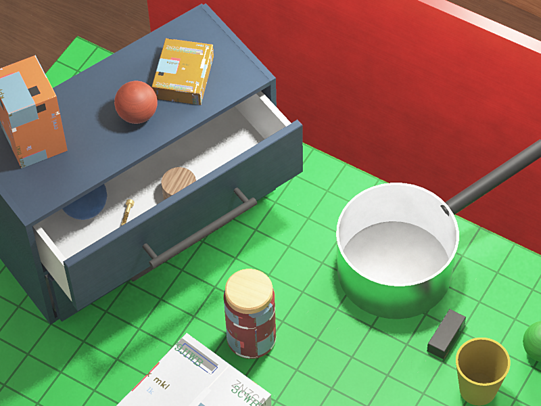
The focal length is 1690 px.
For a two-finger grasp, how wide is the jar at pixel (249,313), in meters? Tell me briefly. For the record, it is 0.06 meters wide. 0.06 meters wide.
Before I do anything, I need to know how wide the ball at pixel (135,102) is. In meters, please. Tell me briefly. 0.05 meters wide.
